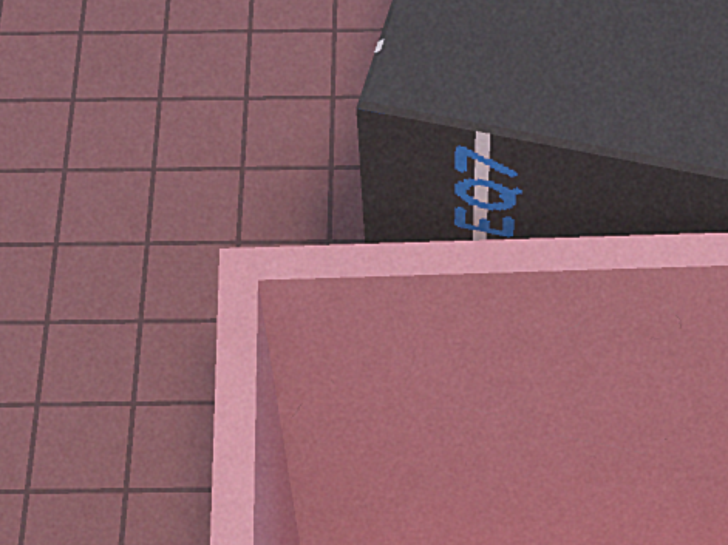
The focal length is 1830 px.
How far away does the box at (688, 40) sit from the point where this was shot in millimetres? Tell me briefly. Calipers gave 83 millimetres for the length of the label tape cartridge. The range from the camera to the box at (688, 40) is 238 mm.
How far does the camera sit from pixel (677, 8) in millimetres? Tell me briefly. Relative to the camera, pixel (677, 8) sits at a depth of 241 mm.
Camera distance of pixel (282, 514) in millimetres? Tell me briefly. Measured from the camera, pixel (282, 514) is 238 mm away.
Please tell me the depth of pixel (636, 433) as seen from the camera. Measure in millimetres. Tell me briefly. Relative to the camera, pixel (636, 433) sits at a depth of 245 mm.
